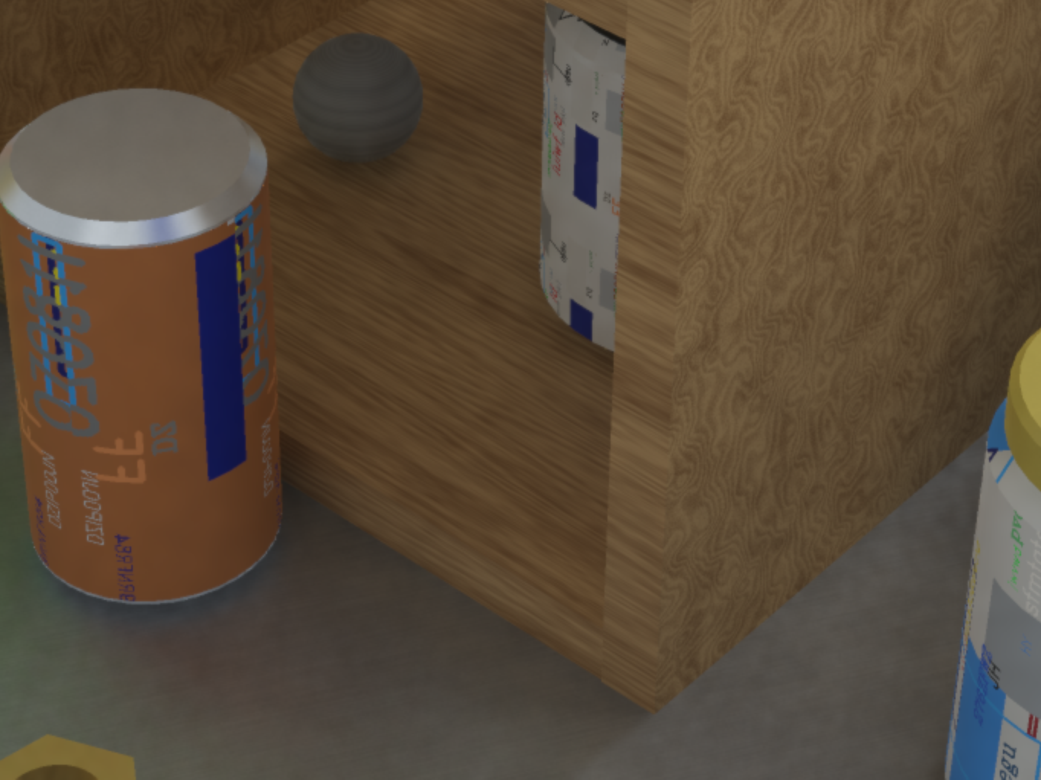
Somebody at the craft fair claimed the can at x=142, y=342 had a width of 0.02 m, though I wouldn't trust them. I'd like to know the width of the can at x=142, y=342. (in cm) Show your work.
Distance from the camera: about 72.0 cm
Edge pixels: (12, 352), (273, 340)
Size in pixels = sqrt((273 - 12)^2 + (352 - 340)^2) = 261 px
Focal length: about 2890 px
Actual size = distance from the camera * size in pixels / focal length = 72.0 * 261 / 2890 = 6.5 cm
